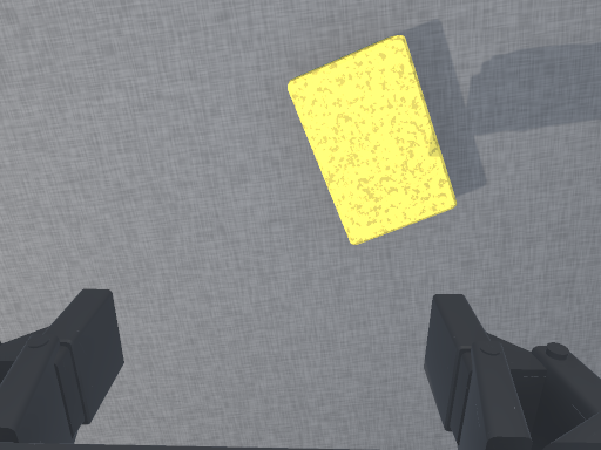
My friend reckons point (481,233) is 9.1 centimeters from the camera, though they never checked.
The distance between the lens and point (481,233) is 33.3 centimeters.
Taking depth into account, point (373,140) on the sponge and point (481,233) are 11.8 centimeters apart.
